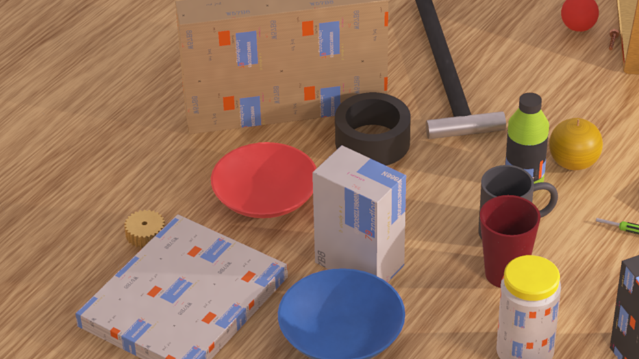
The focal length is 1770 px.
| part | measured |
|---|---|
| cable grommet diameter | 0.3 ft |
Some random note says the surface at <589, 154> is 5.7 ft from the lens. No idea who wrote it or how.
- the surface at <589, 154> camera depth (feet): 7.9
